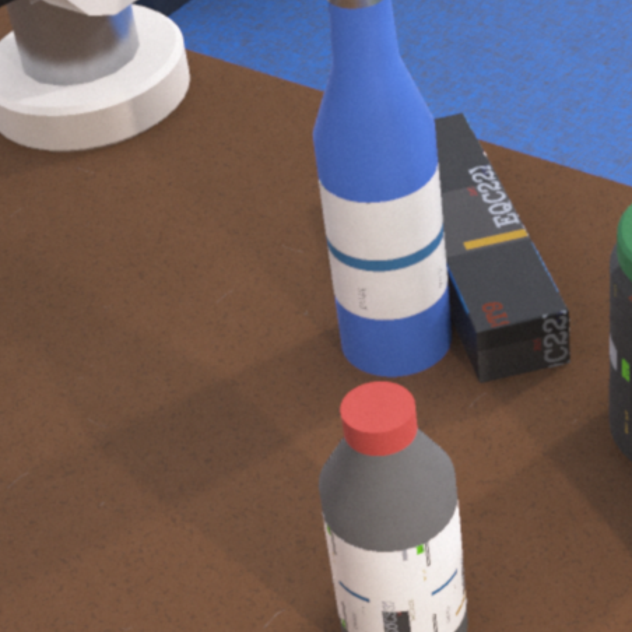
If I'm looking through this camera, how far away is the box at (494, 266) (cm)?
It's 89 centimeters away.
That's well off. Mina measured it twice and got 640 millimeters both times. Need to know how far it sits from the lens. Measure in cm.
It's 64 centimeters away.
